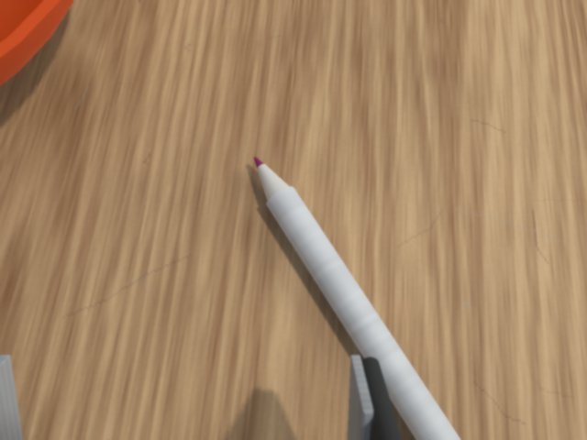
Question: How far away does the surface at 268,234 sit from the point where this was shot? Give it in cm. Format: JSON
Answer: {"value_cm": 14.7}

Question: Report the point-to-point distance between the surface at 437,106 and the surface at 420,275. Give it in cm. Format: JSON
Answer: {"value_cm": 5.3}

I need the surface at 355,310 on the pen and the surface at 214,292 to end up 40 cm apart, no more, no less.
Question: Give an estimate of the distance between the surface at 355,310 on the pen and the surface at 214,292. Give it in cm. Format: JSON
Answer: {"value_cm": 3.5}

